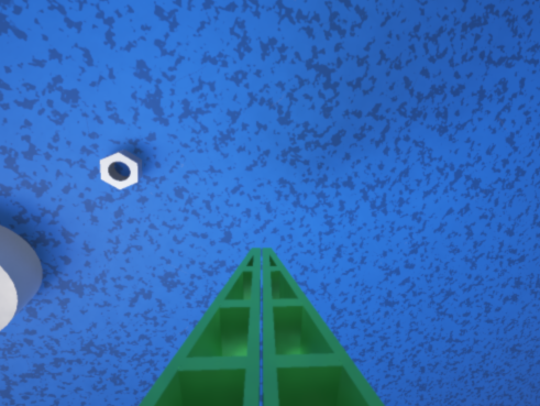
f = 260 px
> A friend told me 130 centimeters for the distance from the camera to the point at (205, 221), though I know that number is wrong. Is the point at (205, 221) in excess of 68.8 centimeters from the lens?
no
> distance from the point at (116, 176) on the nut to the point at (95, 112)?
3.1 centimeters
